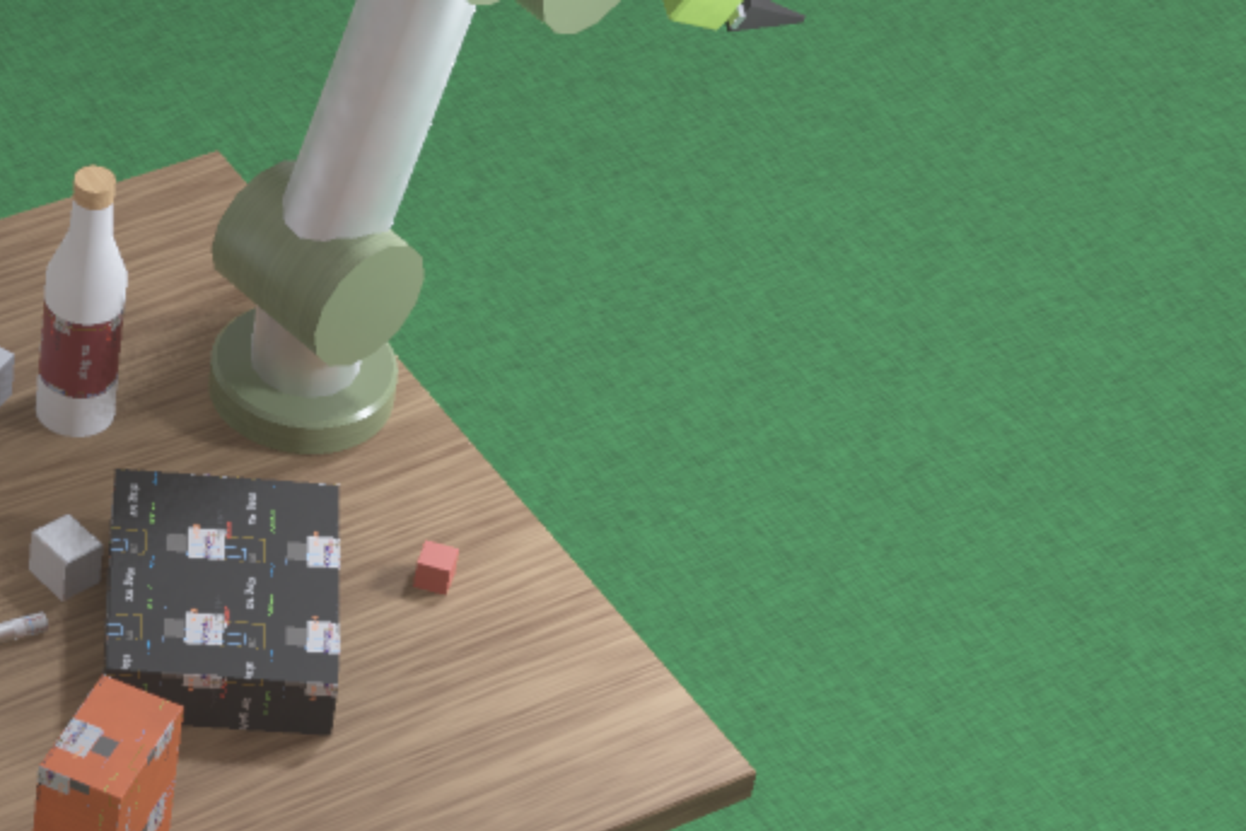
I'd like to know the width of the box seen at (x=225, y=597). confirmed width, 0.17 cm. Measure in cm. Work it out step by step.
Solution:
0.17 cm can't be right, so I'll go by the picture.
Distance from the camera ≈ 372.2 cm
Endpoints: (107, 594), (336, 609)
Size in the image = √((336 − 107)² + (609 − 594)²) = 229 px
Focal length ≈ 5150 px
Actual size = distance from the camera × size in the image ÷ focal length = 372.2 × 229 ÷ 5150 = 16.6 cm
